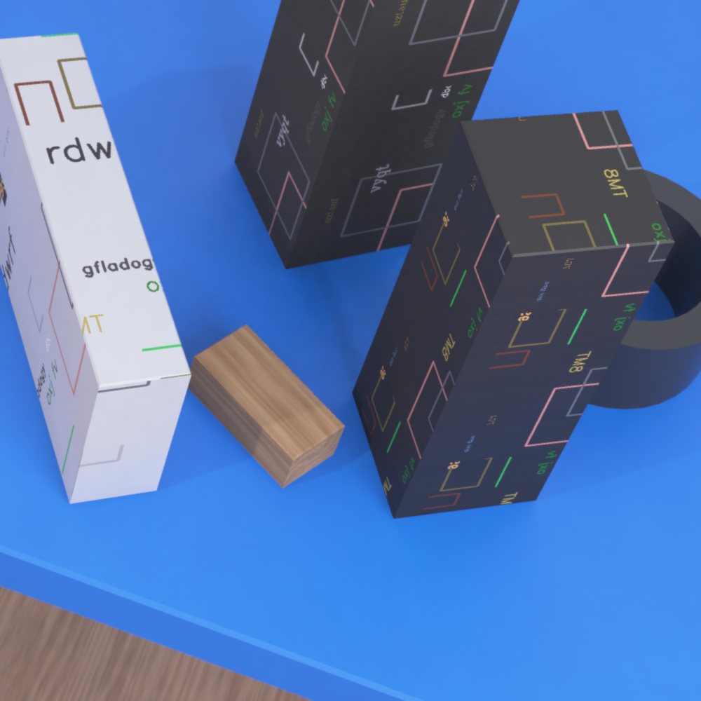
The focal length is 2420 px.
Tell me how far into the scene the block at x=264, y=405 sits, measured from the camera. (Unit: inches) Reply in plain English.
The depth at the block at x=264, y=405 is 41.1 inches.
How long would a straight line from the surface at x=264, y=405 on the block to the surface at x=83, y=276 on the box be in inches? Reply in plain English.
The 3D distance between the surface at x=264, y=405 on the block and the surface at x=83, y=276 on the box comes to 4.3 inches.
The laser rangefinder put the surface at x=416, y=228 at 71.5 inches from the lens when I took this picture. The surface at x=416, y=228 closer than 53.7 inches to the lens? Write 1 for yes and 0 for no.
0
